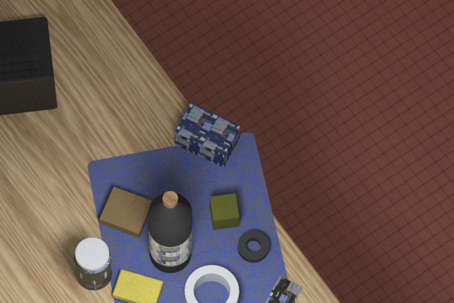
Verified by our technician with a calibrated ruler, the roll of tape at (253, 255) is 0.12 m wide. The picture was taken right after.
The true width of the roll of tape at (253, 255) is 0.12 m.
